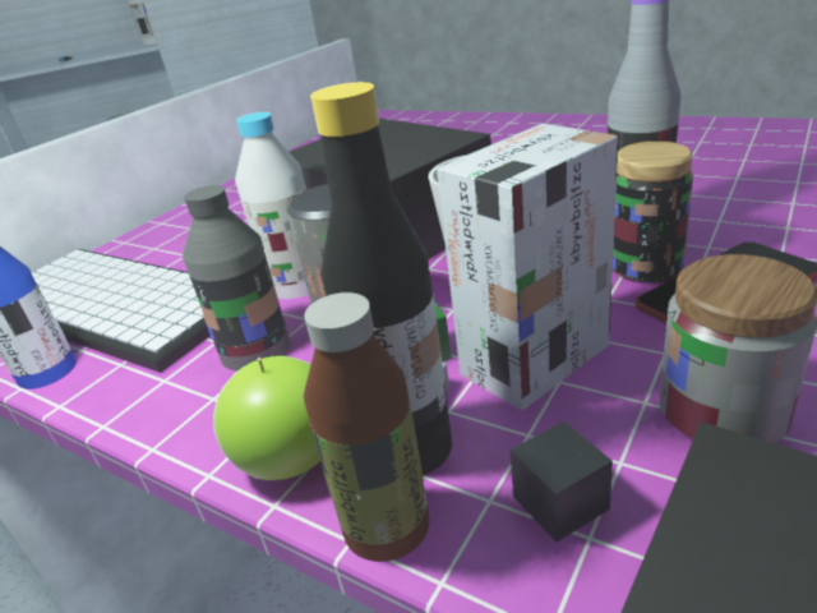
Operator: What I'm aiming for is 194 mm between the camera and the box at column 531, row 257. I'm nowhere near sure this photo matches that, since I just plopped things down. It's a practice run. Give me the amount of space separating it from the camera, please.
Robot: Relative to the camera, the box at column 531, row 257 sits at a depth of 372 mm.
